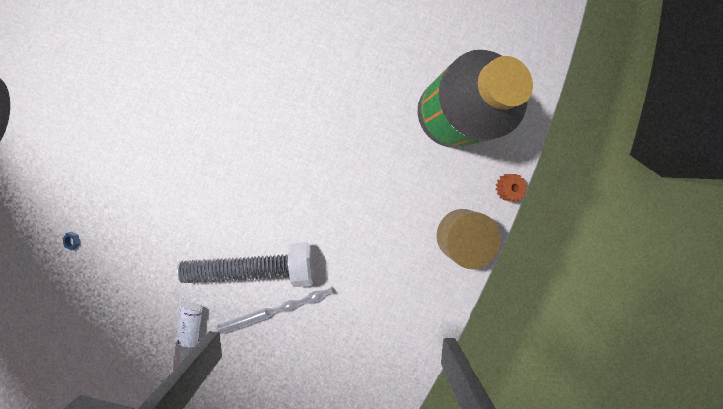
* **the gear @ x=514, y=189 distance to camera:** 34 cm.
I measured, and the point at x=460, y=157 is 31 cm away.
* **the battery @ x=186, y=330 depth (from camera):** 29 cm.
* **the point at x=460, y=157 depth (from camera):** 31 cm.
